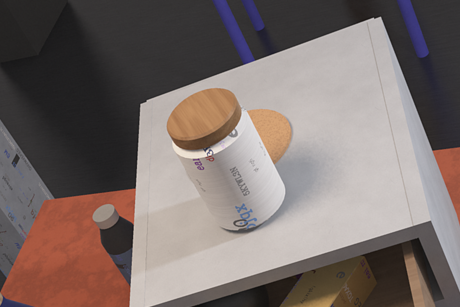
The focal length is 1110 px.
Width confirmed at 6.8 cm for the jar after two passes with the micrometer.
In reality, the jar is 6.8 cm wide.
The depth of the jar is 92.4 cm.
